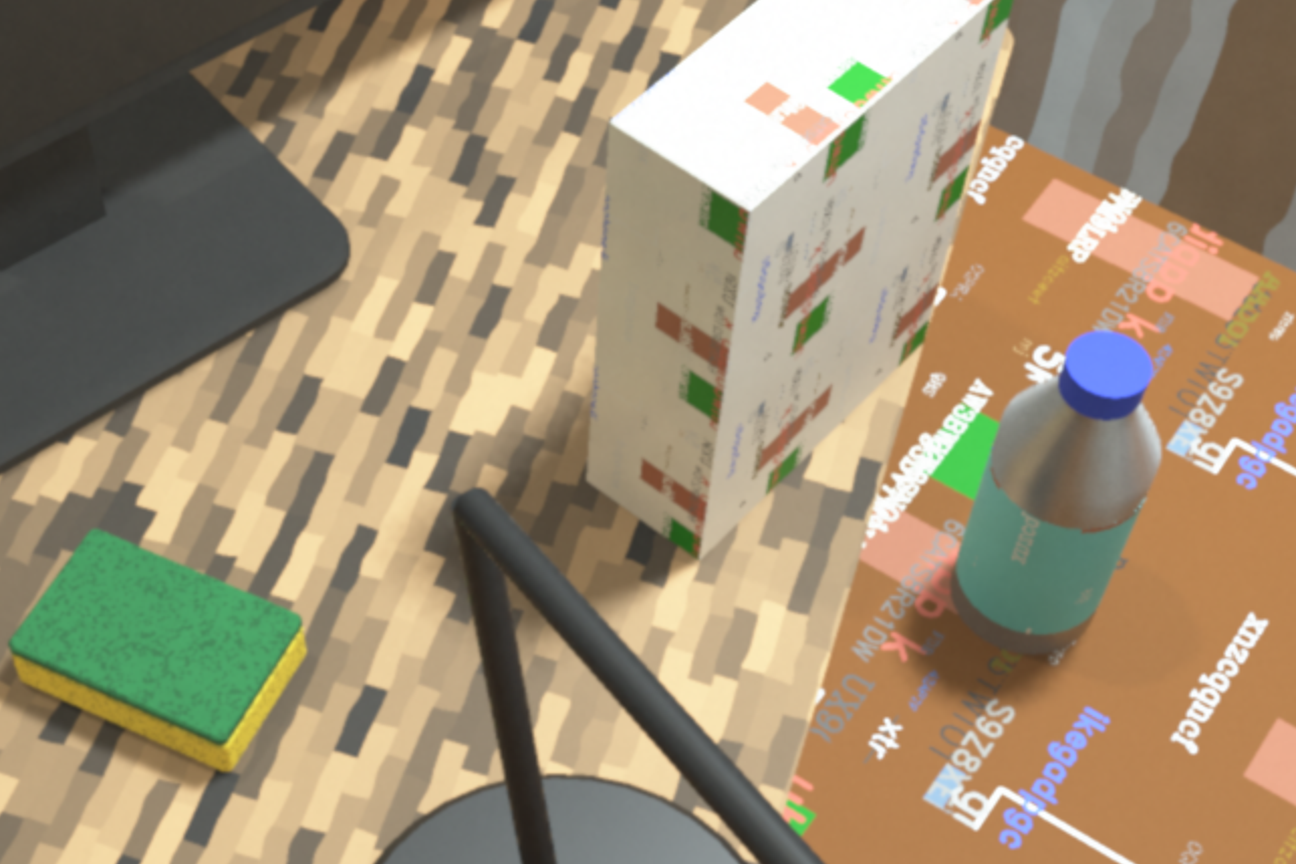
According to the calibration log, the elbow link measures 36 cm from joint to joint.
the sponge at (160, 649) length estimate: 10 cm
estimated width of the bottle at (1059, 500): 6 cm
